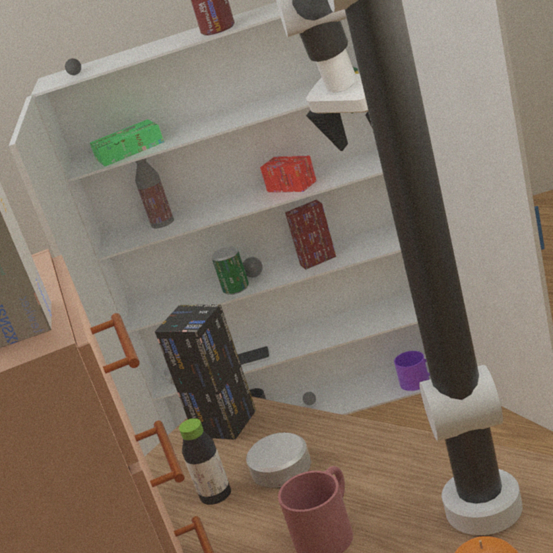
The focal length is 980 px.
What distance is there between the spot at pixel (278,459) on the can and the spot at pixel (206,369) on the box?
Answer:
17 centimetres
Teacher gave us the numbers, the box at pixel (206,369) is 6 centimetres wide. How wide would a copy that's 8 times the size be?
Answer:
48 centimetres
